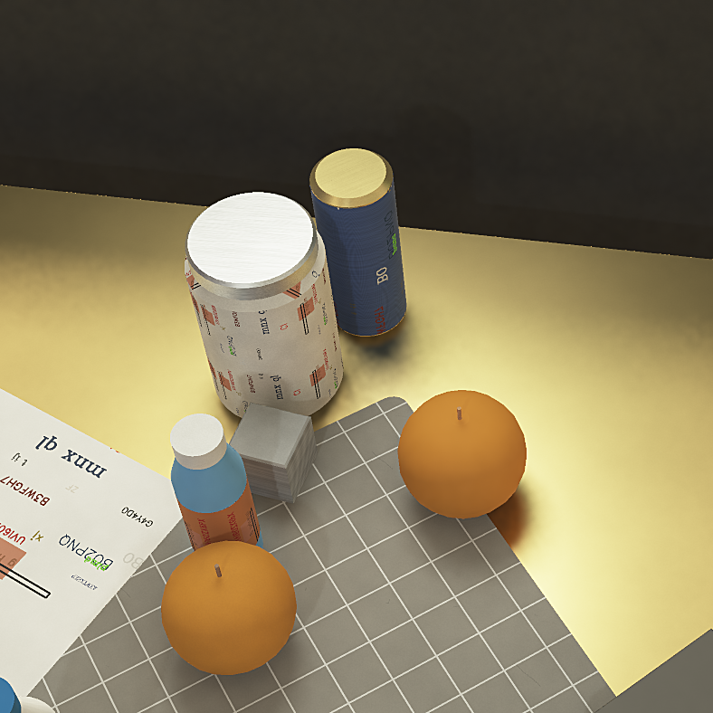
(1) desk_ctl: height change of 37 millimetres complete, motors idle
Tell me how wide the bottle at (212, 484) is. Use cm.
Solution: 4.1 cm.
